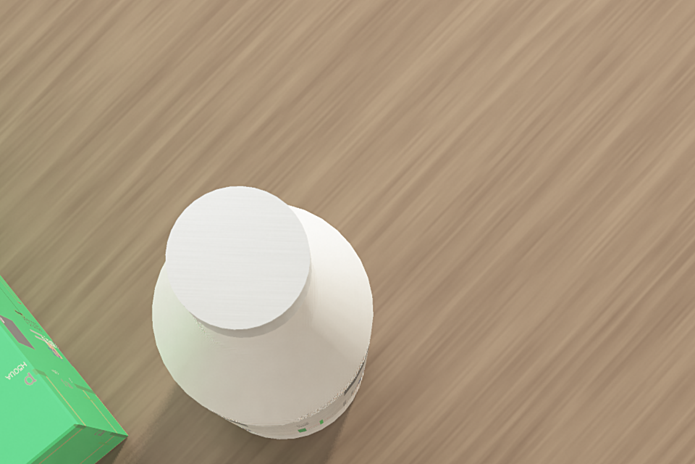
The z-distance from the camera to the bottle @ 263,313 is 0.294 metres.
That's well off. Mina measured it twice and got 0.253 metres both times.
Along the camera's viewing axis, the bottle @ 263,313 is 0.253 metres out.
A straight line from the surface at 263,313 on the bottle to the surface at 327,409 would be 0.112 metres long.
